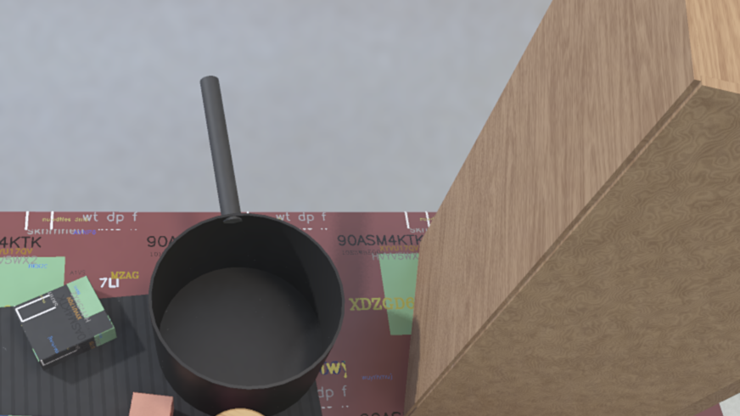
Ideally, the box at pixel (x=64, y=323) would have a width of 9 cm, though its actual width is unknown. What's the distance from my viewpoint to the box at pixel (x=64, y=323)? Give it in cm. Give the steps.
Actual span ~ 8.5 cm
Endpoints: (28, 338), (102, 305)
Apparent span = sqrt((102 - 28)**2 + (338 - 305)**2) = 81 px
Focal length ~ 740 px
Depth = focal length * actual span / apparent span = 740 * 8.5 / 81 = 77.7 cm
